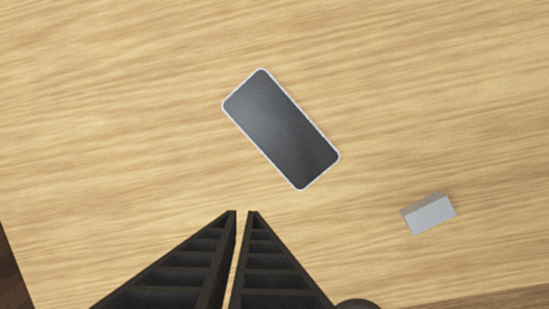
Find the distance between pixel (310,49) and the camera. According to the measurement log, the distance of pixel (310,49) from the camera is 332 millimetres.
332 millimetres
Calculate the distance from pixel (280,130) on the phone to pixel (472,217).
~214 millimetres
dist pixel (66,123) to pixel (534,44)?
~456 millimetres
